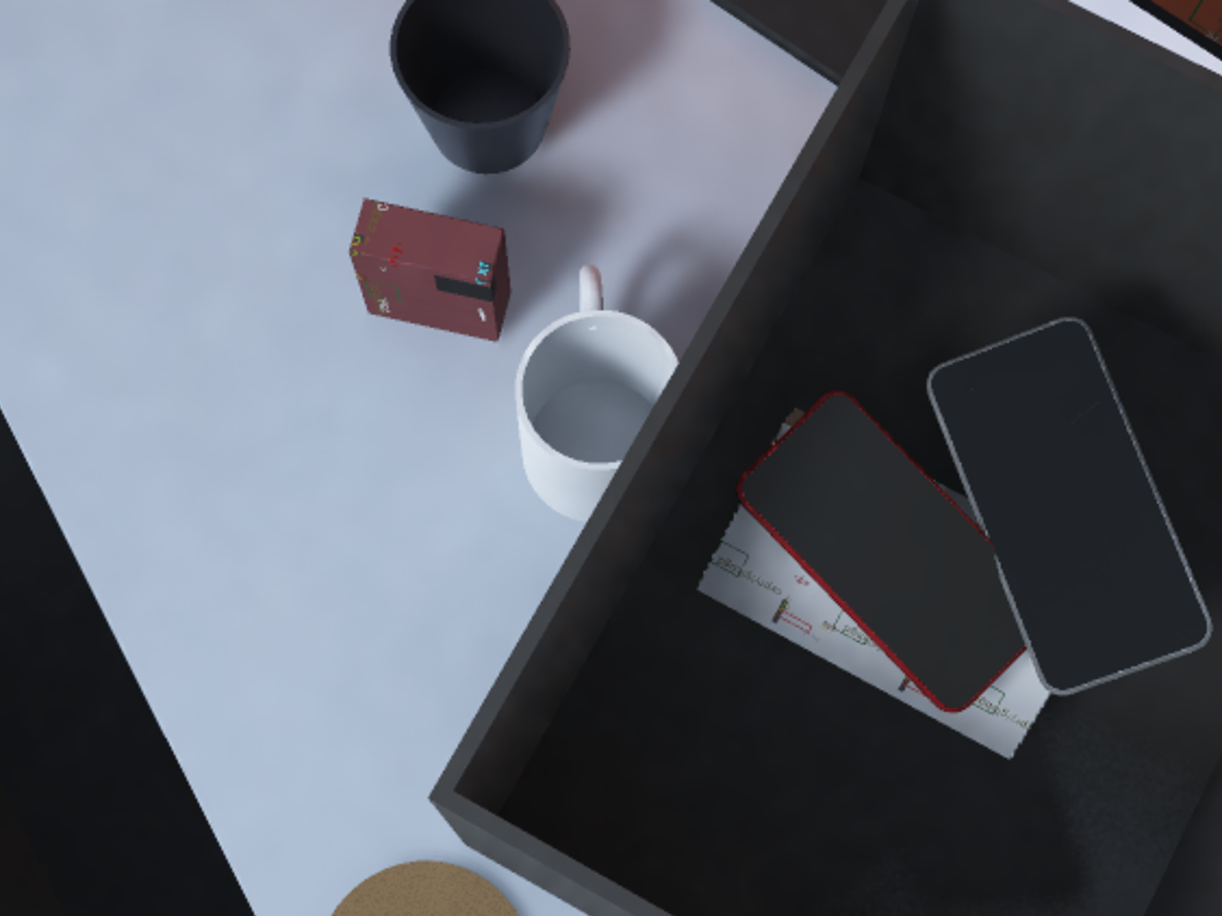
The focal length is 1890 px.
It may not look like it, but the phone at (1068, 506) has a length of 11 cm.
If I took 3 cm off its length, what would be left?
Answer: 8 cm
